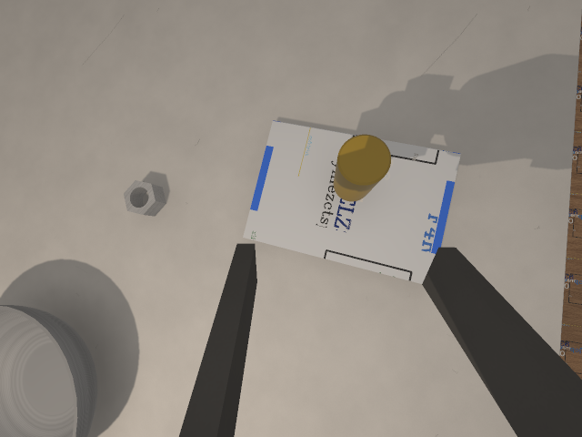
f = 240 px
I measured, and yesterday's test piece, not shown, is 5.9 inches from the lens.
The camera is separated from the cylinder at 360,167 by 5.9 inches.
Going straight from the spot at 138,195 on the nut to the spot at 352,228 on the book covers 8.7 inches.
